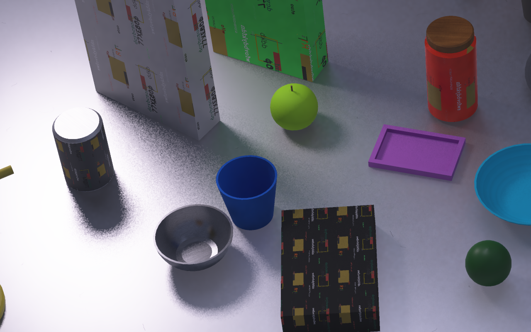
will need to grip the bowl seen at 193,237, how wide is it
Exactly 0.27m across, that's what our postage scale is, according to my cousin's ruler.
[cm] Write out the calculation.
Distance ≈ 246.6 cm
Edges: (153, 237), (232, 237)
Span in pixels = 232 − 153 = 79 px
Focal length ≈ 1750 px
True span = distance × span in pixels / focal length = 246.6 × 79 / 1750 = 11.1 cm
